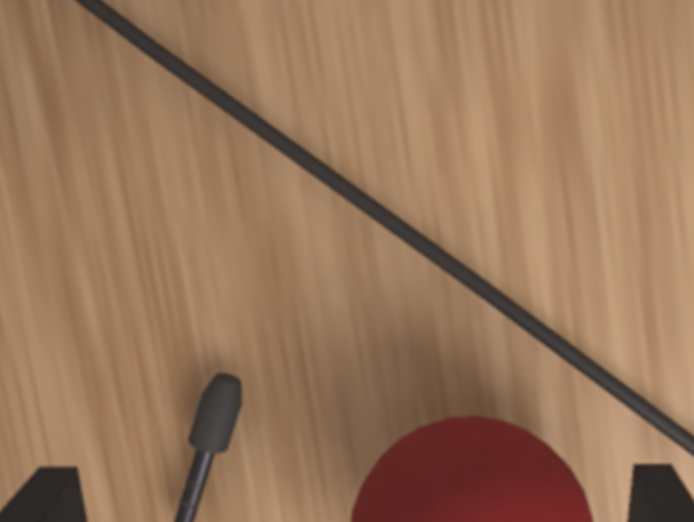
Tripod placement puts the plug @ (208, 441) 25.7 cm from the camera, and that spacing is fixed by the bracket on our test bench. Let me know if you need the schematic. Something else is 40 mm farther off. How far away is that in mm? 297 mm
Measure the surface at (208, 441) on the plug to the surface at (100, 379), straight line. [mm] 46 mm
